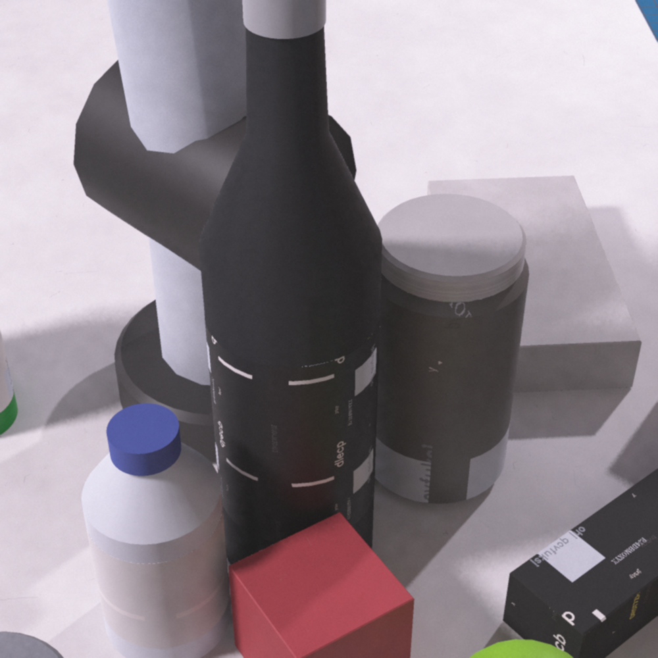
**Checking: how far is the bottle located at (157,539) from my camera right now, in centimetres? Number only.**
50.5

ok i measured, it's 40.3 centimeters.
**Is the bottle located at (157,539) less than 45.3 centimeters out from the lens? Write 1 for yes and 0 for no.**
1

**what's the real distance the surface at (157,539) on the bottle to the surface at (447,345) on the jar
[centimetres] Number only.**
12.7

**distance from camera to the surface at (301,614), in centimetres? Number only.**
40.8

